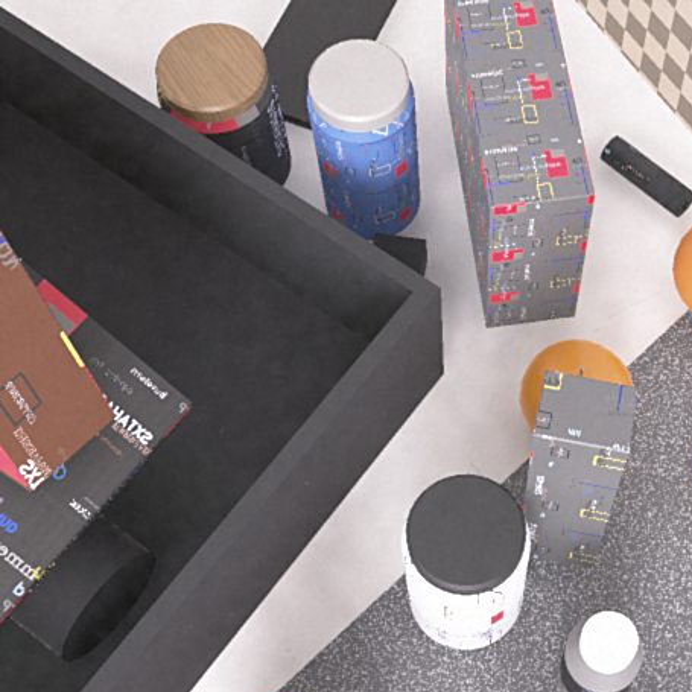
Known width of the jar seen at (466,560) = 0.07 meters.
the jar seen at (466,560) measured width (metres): 0.07
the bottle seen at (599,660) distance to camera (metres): 0.76
